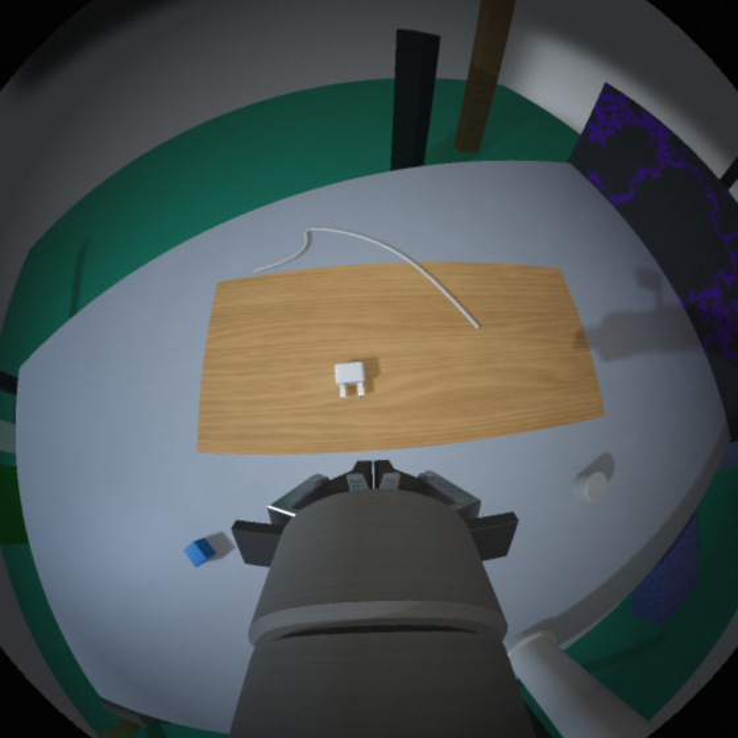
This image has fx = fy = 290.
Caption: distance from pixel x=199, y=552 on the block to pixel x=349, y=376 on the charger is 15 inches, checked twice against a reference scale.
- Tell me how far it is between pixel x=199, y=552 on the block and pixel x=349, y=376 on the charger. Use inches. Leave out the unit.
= 15
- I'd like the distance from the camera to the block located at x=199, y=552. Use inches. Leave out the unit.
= 13.1
